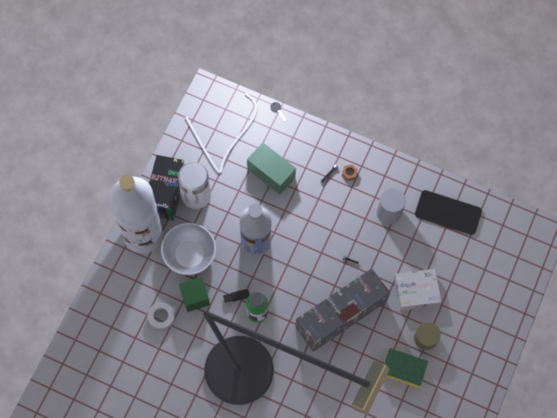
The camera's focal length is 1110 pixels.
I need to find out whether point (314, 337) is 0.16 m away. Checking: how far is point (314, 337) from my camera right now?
Roughly 2.32 m.

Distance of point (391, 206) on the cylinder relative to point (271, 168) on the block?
Around 0.28 m, point to point.

